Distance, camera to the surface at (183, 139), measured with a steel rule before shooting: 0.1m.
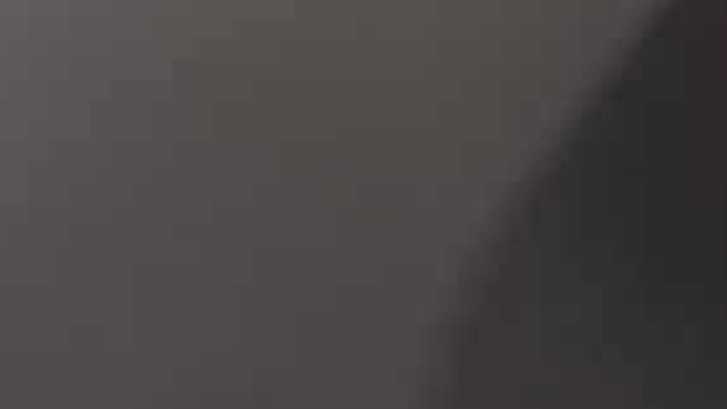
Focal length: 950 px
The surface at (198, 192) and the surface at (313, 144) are 0.013m apart.
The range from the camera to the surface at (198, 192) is 0.102m.
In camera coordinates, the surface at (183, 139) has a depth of 0.1m.
